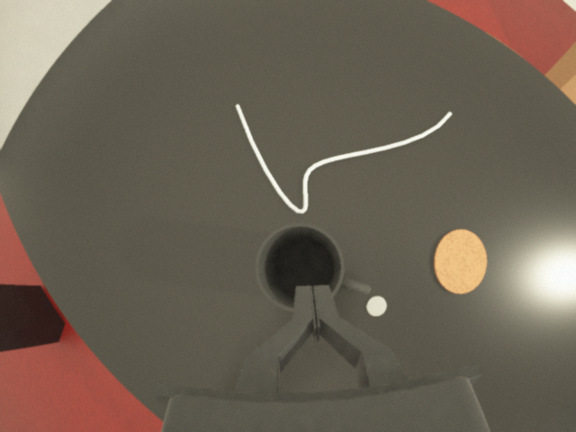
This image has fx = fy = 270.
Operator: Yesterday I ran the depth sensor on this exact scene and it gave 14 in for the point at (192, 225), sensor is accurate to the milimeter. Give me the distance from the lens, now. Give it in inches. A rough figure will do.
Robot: 14 in
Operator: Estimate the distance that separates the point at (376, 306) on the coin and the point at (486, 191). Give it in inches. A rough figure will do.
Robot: 9 in
